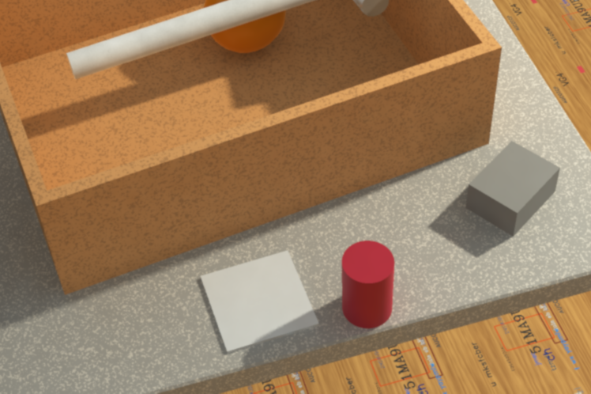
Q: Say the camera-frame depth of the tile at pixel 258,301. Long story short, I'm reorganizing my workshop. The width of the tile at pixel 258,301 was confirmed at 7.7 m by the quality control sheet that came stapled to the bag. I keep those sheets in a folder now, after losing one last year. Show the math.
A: 7.7 m can't be right, so I'll go by the picture.
Real size ≈ 7.7 cm
Opposite edges: (213, 314), (302, 287)
Apparent size = √((302 - 213)² + (314 - 287)²) = 93 px
Focal length ≈ 1160 px
Distance from the camera = focal length × real size / apparent size = 1160 × 7.7 / 93 = 96.0 cm
